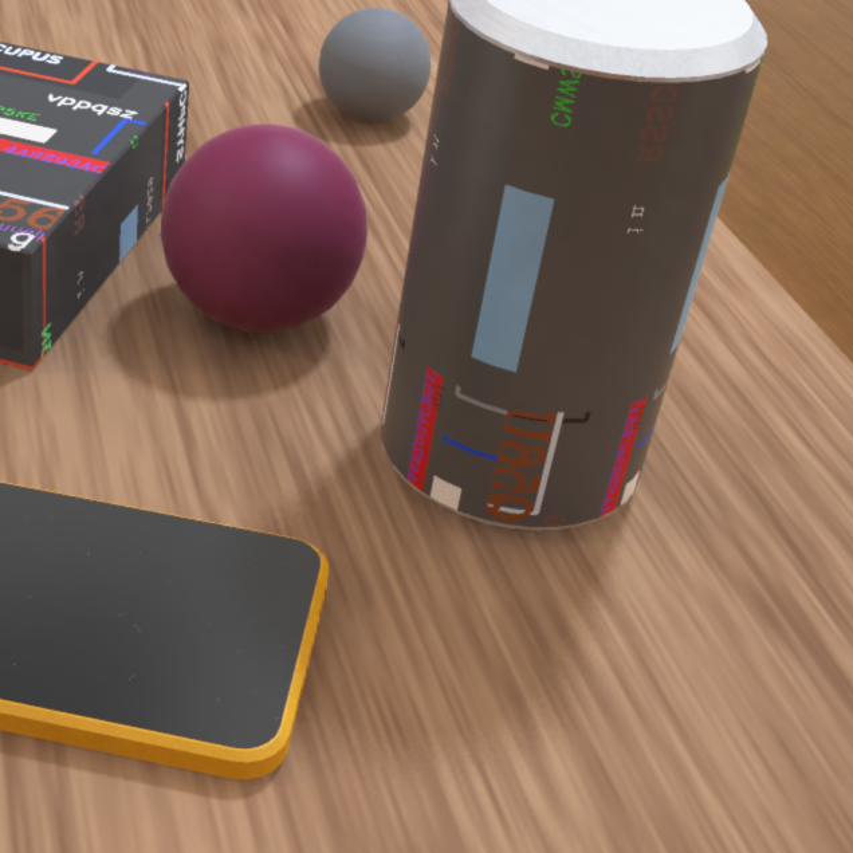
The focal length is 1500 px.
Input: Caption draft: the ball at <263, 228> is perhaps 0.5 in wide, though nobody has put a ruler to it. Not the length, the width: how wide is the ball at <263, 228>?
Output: 2.2 in.
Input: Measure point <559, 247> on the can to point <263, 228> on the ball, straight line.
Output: 3.8 in.
